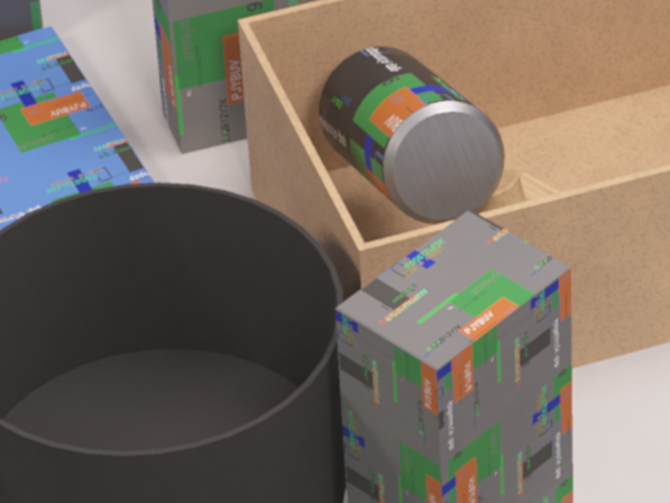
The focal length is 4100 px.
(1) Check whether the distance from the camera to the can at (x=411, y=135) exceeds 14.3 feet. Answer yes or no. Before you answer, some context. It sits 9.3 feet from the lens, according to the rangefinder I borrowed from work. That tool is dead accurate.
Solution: no
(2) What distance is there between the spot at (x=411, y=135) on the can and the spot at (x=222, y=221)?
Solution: Straight line: 0.5 feet.
